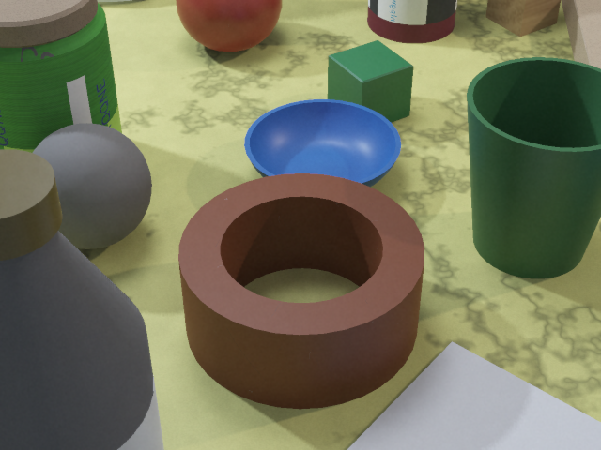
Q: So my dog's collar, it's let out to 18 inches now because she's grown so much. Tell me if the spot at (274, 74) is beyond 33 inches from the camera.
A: No.
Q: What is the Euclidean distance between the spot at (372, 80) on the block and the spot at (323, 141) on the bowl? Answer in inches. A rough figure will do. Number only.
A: 2
